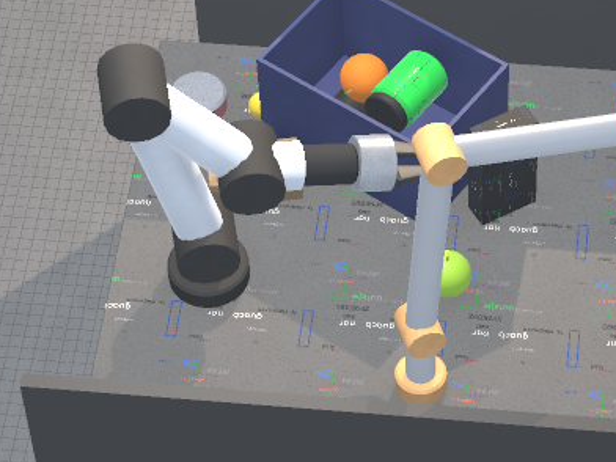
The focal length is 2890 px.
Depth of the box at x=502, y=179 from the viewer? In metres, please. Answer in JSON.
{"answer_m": 4.08}

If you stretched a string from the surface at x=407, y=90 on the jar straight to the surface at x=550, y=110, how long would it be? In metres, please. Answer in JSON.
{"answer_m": 0.27}

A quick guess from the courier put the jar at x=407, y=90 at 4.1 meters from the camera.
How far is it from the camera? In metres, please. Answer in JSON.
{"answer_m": 4.11}

